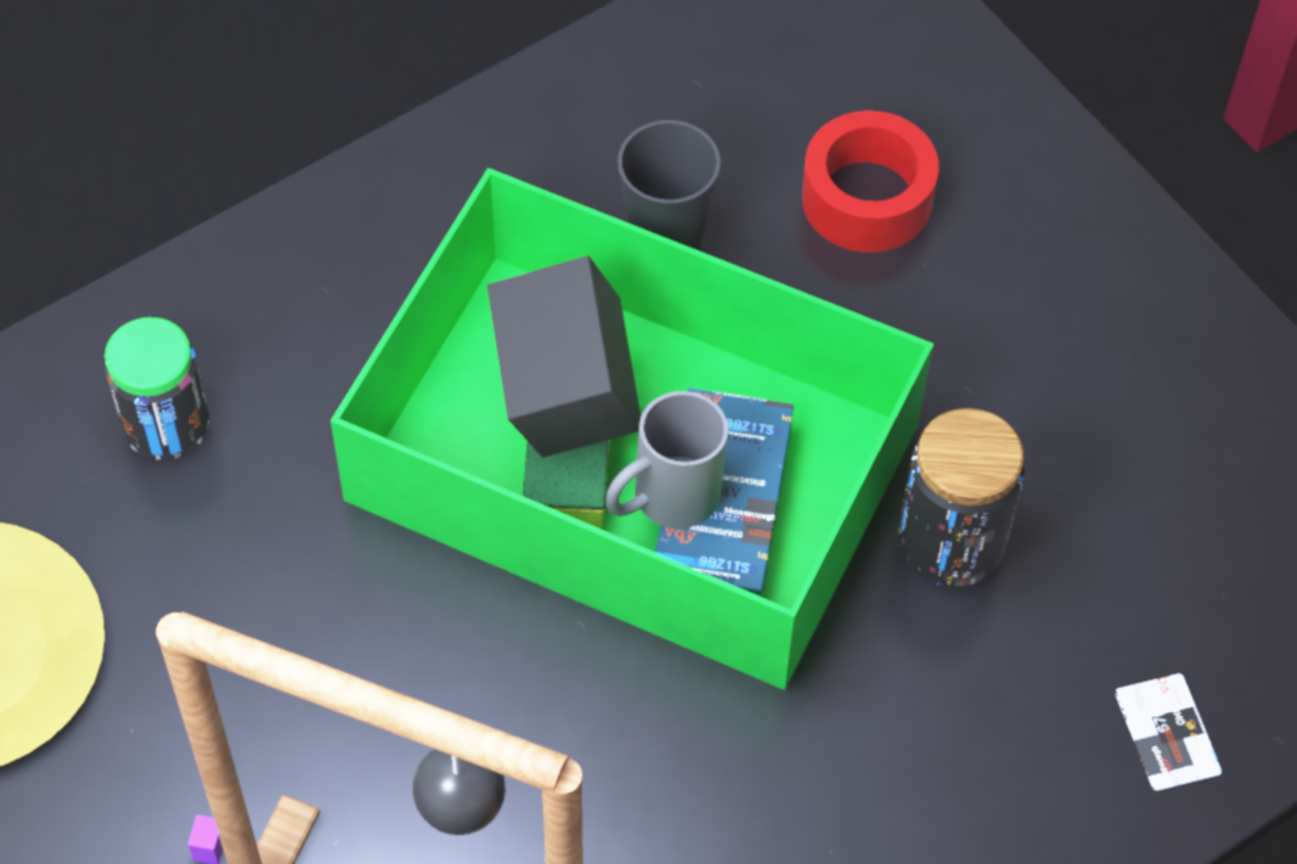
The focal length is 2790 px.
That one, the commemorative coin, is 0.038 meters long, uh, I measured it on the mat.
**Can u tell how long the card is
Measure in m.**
0.08

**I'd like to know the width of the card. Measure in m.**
0.05

